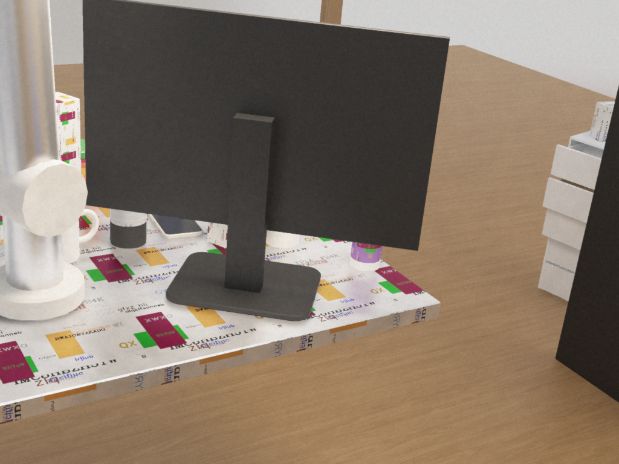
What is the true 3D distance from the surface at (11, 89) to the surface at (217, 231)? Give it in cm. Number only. 47.5
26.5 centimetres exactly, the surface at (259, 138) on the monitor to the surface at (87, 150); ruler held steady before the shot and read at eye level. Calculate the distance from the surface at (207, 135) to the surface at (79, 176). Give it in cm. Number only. 19
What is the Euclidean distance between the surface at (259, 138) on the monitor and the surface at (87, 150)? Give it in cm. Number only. 26.5
